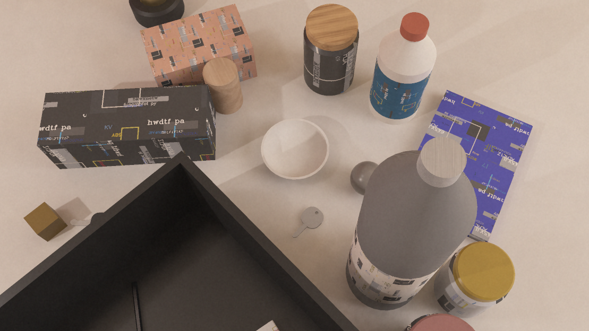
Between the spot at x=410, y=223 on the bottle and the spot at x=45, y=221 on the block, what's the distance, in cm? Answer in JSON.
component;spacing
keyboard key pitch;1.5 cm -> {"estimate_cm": 44.7}
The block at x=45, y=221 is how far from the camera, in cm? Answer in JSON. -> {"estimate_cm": 64.1}
